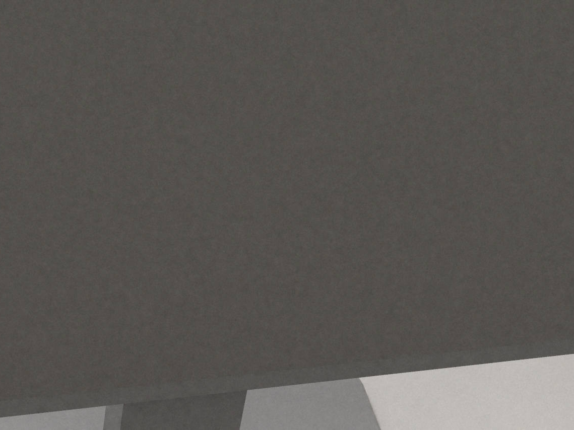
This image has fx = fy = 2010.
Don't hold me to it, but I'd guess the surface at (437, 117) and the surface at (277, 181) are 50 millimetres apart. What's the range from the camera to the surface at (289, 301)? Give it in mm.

825 millimetres

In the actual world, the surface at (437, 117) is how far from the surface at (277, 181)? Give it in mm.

66 millimetres

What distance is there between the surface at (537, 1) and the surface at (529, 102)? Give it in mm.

51 millimetres

